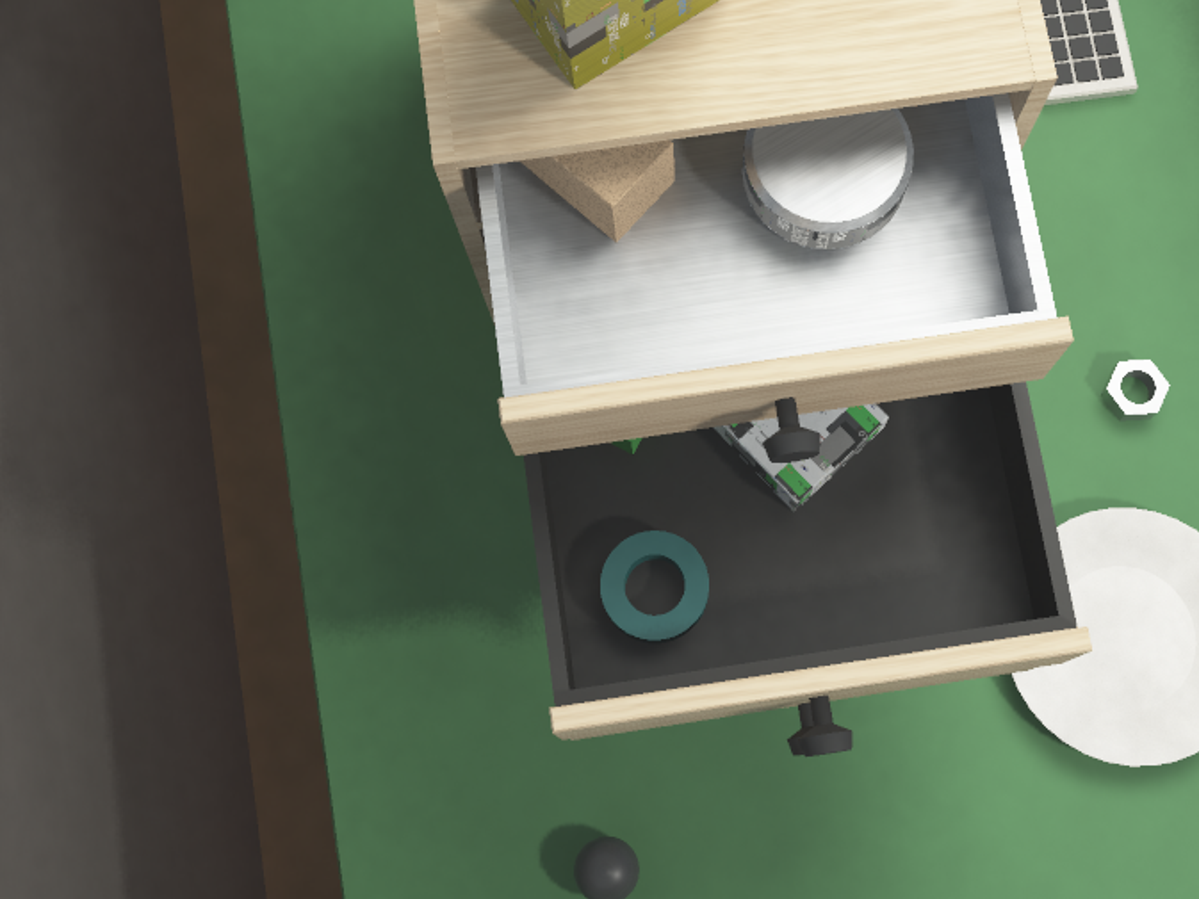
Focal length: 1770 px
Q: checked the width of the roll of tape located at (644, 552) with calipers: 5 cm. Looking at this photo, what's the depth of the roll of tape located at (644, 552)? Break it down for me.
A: Real size = 5.0 cm (given)
Endpoints: (601, 587), (708, 587)
Size in pixels = 708 − 601 = 107 px
Depth = focal length × real size ÷ size in pixels = 1770 × 5.0 ÷ 107 = 82.7 cm
